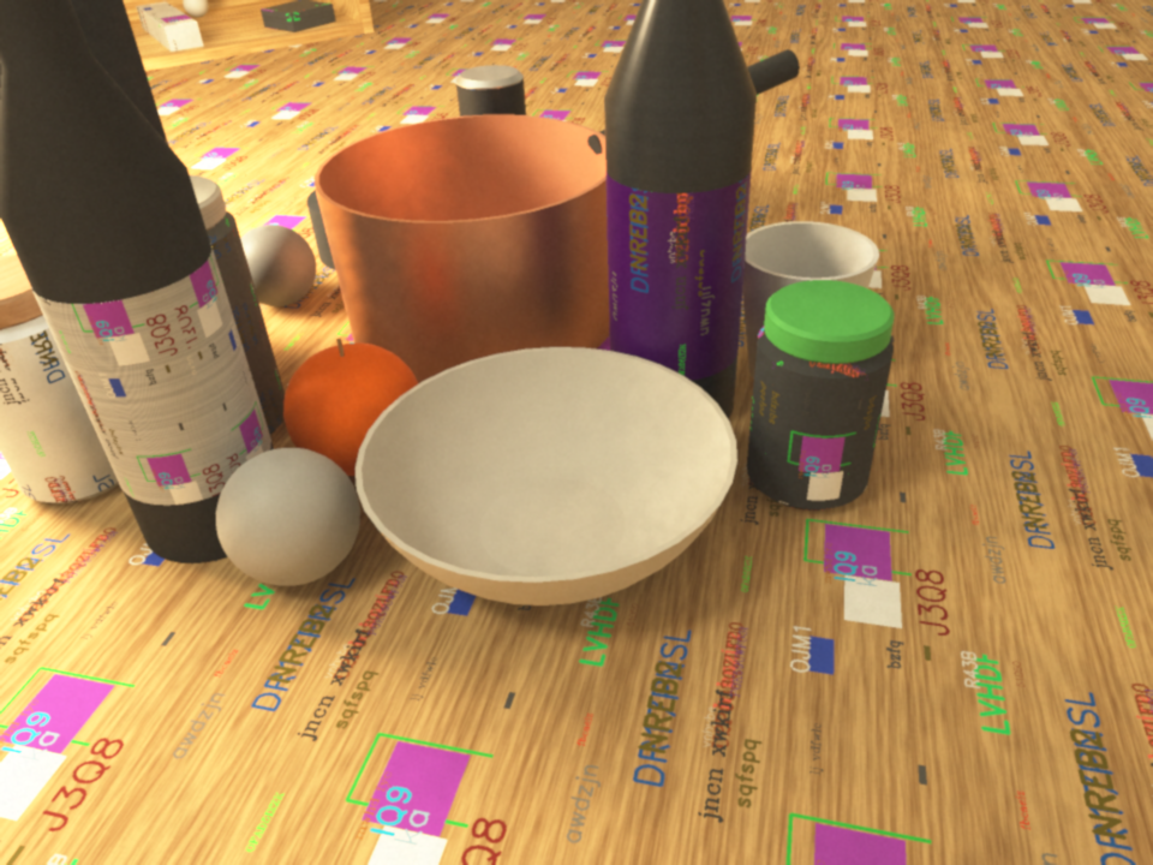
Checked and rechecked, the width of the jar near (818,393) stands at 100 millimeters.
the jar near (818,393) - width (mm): 100
